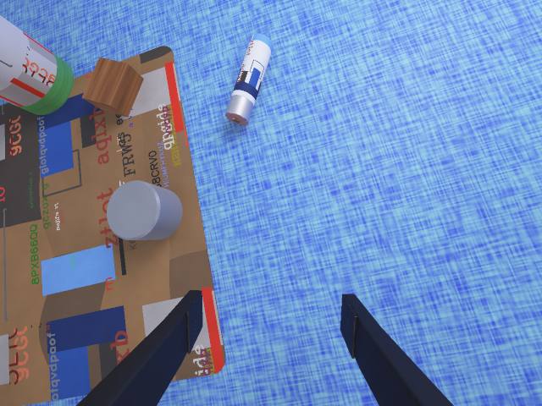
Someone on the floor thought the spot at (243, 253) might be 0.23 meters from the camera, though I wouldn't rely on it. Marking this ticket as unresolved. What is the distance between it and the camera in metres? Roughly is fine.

about 0.17 meters

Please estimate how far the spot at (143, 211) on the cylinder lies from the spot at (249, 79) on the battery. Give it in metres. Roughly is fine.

about 0.12 meters

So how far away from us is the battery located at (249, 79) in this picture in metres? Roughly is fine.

about 0.17 meters

